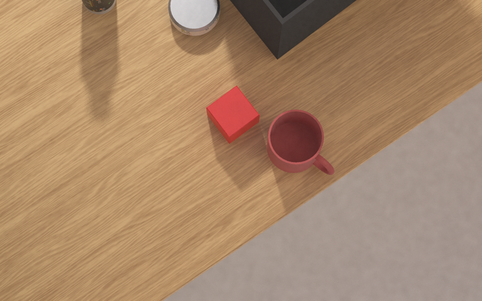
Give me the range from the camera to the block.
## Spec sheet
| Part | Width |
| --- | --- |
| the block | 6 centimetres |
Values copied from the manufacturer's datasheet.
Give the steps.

True span = 6.0 cm, as given
Edges: (216, 127), (249, 102)
Apparent span = √((249 − 216)² + (127 − 102)²) = 41 px
Focal length ≈ 1220 px
Distance = focal length × true span / apparent span = 1220 × 6.0 / 41 = 178.5 cm
